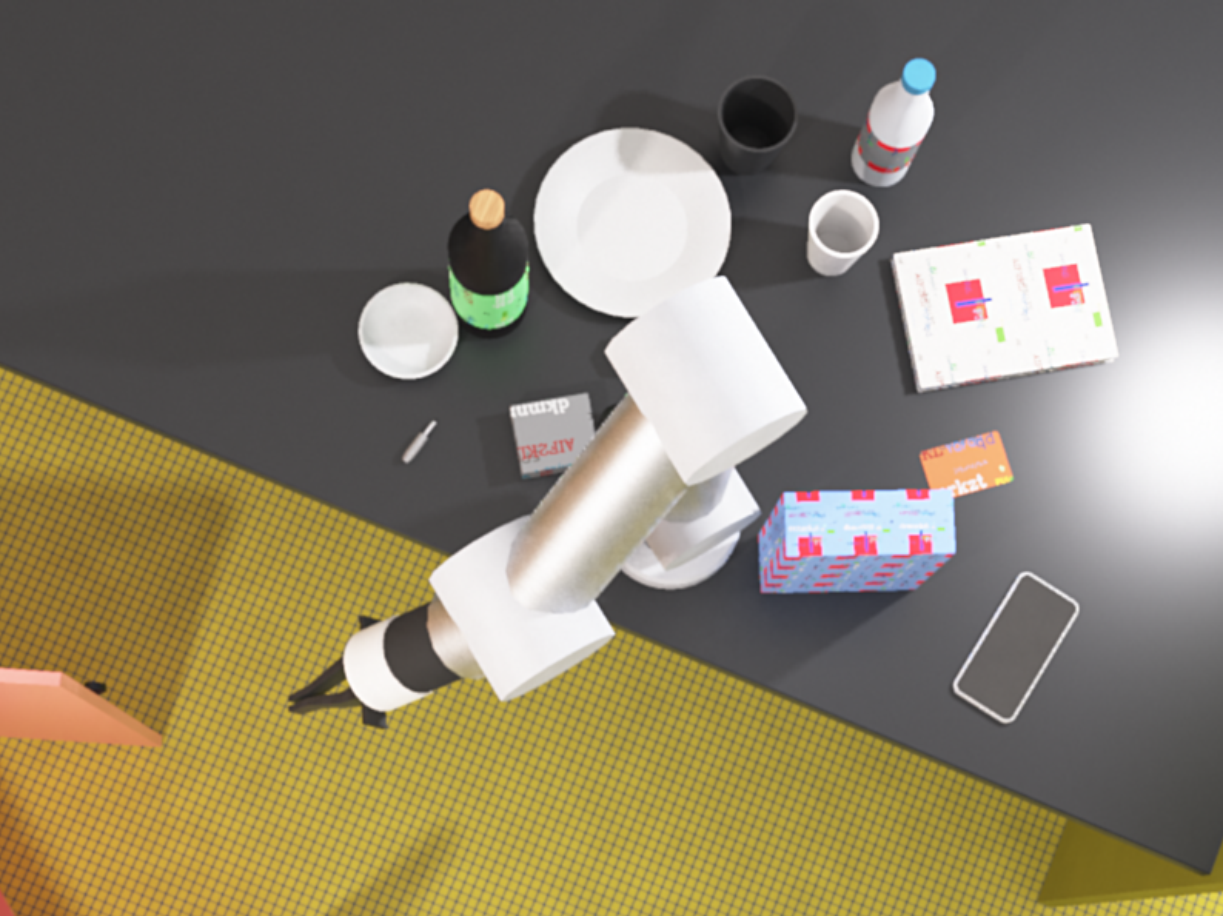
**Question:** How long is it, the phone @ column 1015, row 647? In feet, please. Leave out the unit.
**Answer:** 0.5

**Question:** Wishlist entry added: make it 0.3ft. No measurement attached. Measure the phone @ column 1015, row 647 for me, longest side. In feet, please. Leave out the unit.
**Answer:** 0.5

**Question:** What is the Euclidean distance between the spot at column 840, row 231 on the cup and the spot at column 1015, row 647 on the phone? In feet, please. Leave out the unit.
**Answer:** 1.5

